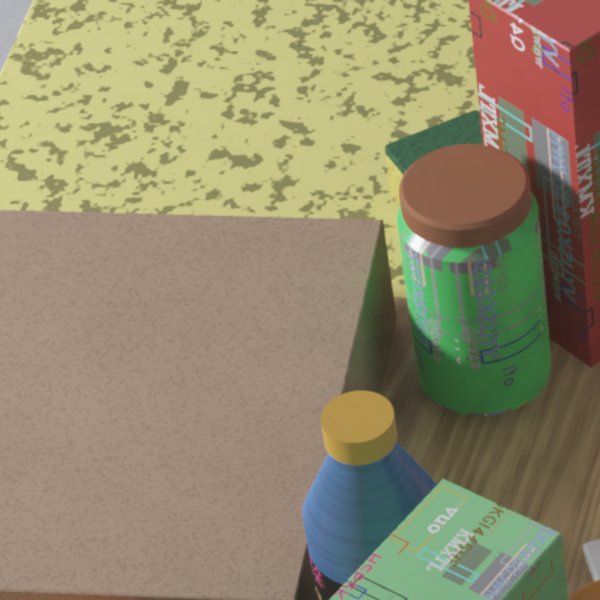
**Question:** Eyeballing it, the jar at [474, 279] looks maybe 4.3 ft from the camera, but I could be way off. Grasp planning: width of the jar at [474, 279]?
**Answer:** 0.2 ft

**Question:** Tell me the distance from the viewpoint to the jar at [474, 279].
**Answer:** 4.1 ft

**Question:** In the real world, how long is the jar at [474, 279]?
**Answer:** 0.5 ft

